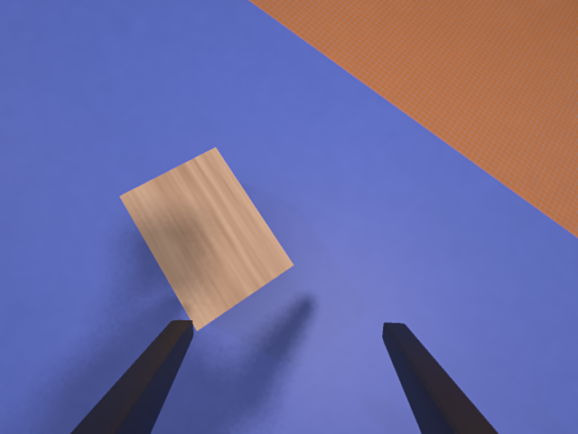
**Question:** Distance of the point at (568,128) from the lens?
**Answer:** I'd say 116.7cm.

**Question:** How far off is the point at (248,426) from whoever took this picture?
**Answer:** That's 14.6cm.

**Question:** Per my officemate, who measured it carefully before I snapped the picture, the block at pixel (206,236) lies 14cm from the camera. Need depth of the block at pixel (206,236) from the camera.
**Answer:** The answer is 14cm.

